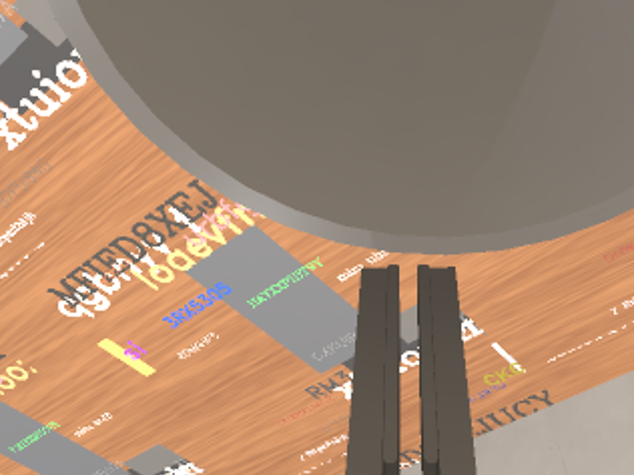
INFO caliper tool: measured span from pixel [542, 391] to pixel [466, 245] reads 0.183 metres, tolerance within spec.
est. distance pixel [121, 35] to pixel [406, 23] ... 0.055 metres
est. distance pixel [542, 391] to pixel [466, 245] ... 0.183 metres
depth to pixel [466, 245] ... 0.076 metres
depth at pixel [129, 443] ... 0.29 metres
